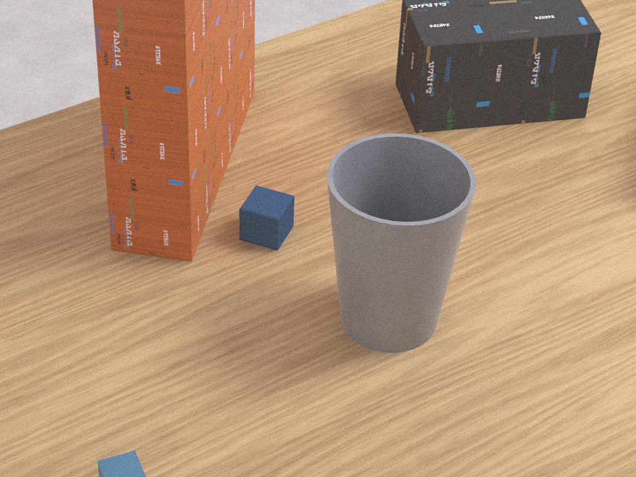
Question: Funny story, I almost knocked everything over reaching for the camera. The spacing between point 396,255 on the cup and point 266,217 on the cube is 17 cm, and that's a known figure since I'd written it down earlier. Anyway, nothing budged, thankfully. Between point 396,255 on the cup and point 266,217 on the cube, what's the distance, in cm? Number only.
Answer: 17

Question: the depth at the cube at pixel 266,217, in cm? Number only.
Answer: 112.6

